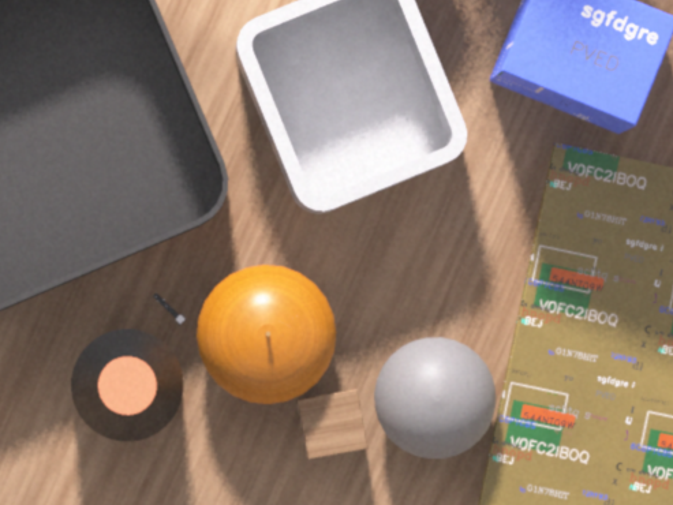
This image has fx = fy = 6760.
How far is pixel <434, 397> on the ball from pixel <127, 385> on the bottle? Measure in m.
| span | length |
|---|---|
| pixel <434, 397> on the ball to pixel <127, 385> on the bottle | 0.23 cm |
I think there's been a mix-up: it looks like 0.23 metres, not 0.23 cm.

